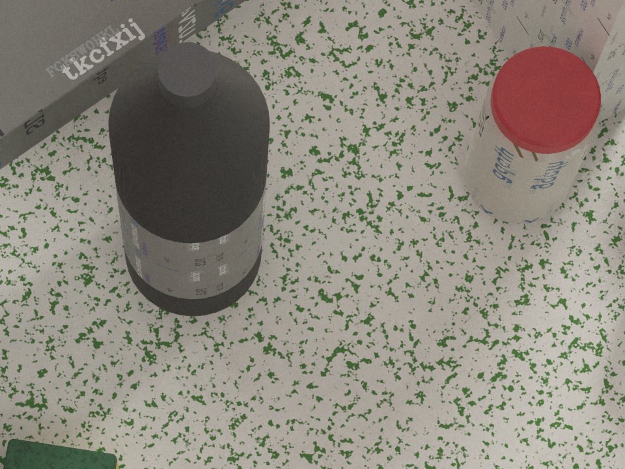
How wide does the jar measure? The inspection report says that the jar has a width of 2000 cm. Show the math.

2000 cm can't be right, so I'll go by the picture.
Depth ≈ 133.7 cm
Opposite edges: (480, 113), (584, 156)
Apparent size = √((584 - 480)² + (156 - 113)²) = 113 px
Focal length ≈ 2240 px
Real size = depth × apparent size / focal length = 133.7 × 113 / 2240 = 6.7 cm
